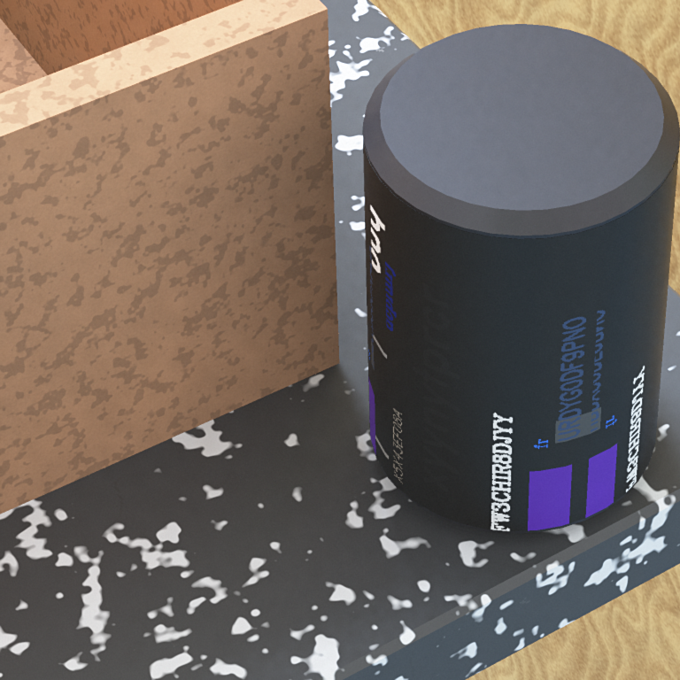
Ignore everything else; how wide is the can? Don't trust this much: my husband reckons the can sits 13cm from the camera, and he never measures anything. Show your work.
Distance ≈ 69.1 cm
Endpoints: (367, 278), (668, 278)
Size in the image = 668 − 367 = 301 px
Focal length ≈ 2890 px
True size = distance × size in the image ÷ focal length = 69.1 × 301 ÷ 2890 = 7.2 cm
